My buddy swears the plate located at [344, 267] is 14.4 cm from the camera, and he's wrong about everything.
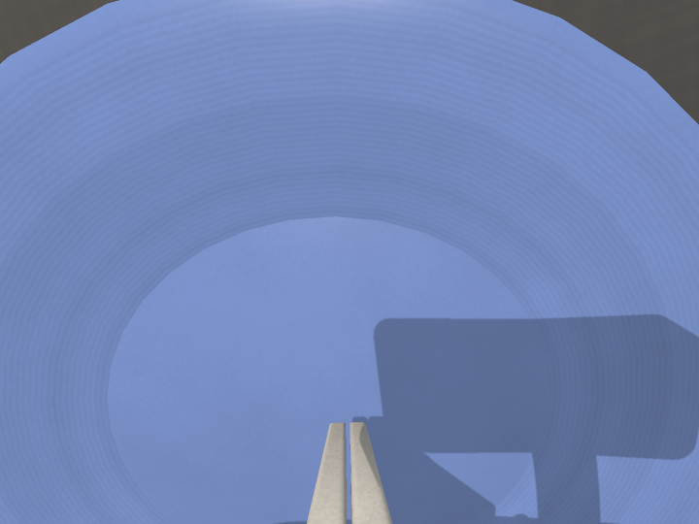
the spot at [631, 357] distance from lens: 10.9 cm
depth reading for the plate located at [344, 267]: 10.4 cm
